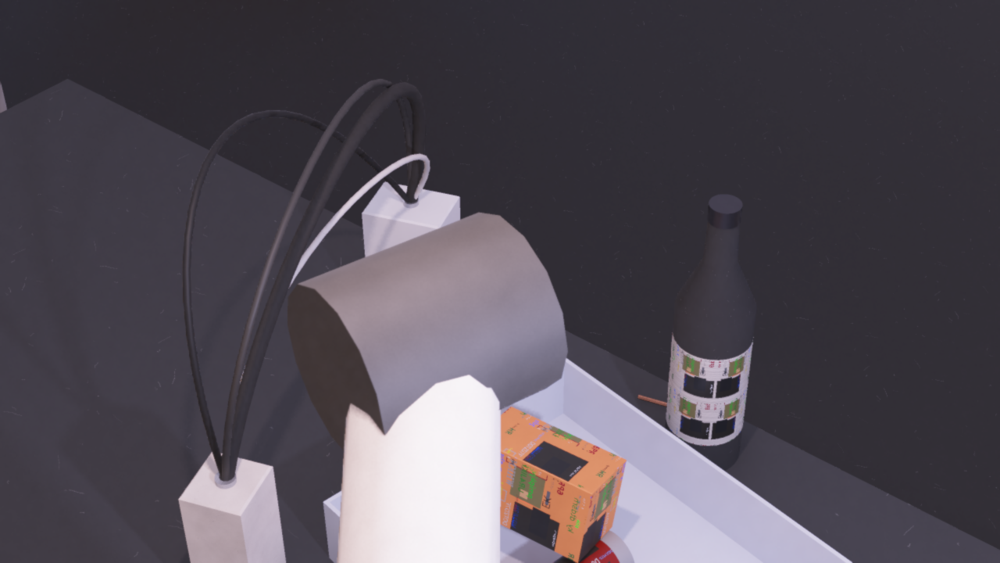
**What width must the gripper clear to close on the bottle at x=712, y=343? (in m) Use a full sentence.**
The width of the bottle at x=712, y=343 is 0.07 metres.

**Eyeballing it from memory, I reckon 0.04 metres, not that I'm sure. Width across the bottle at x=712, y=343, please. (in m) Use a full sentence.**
In reality, the bottle at x=712, y=343 is 0.07 metres wide.

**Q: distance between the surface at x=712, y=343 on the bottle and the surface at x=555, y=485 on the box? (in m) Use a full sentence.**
Measured point to point, the surface at x=712, y=343 on the bottle and the surface at x=555, y=485 on the box are 0.21 metres apart.

